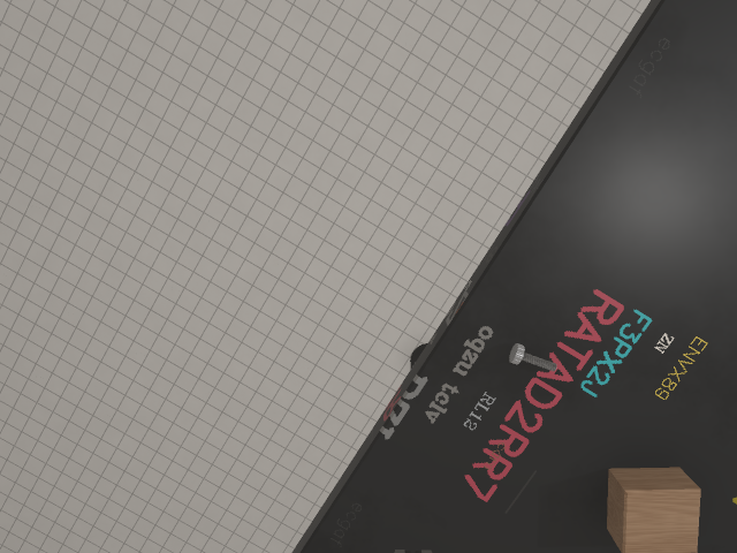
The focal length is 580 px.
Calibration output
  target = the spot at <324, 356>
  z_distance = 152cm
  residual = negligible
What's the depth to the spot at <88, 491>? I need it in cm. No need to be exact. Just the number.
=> 161
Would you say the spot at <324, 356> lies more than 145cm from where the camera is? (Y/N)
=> Y
